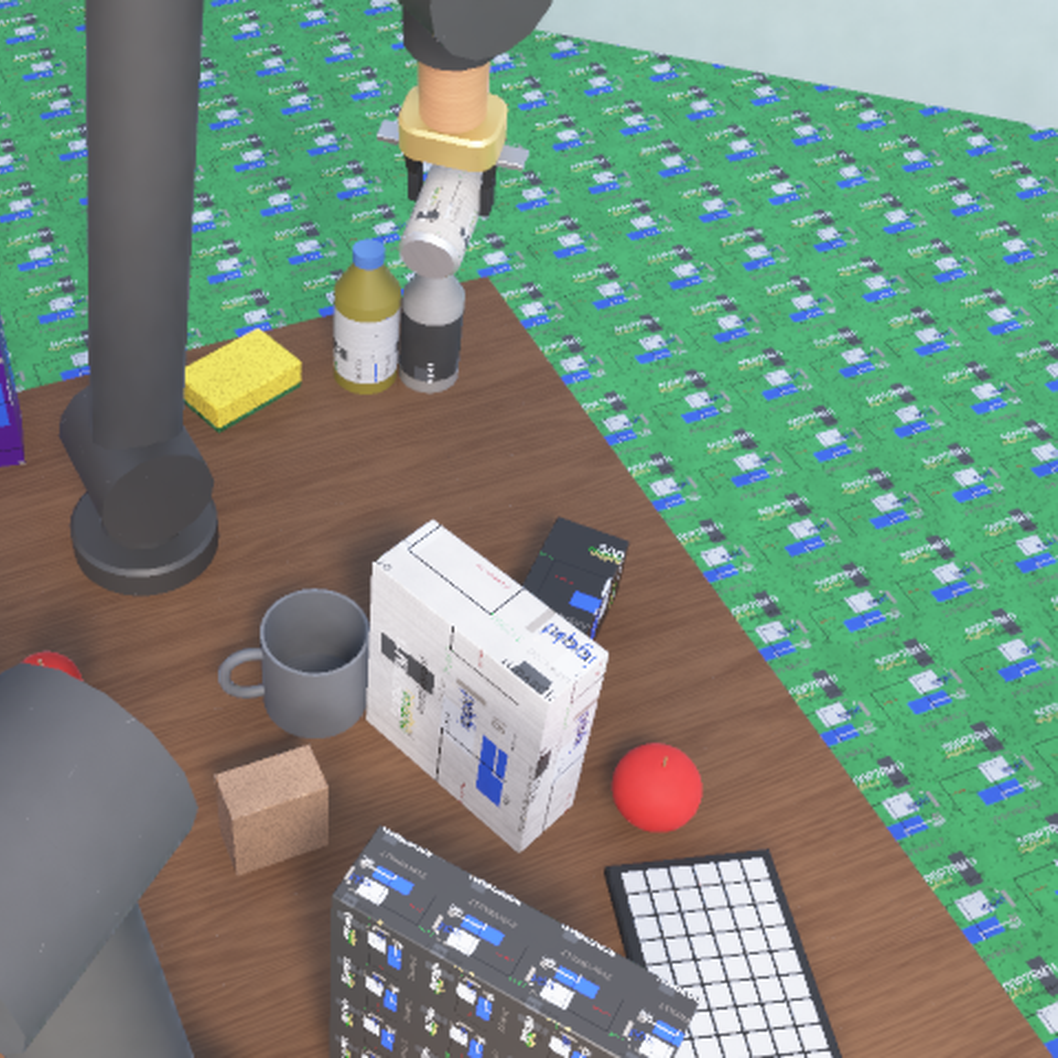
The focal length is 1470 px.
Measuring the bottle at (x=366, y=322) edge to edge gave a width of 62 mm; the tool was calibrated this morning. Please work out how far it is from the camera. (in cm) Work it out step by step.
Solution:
True size = 6.2 cm (your figure)
Endpoints: (333, 317), (397, 317)
Size in the image = 397 - 333 = 64 px
Depth = focal length * true size / size in the image = 1470 * 6.2 / 64 = 142.4 cm
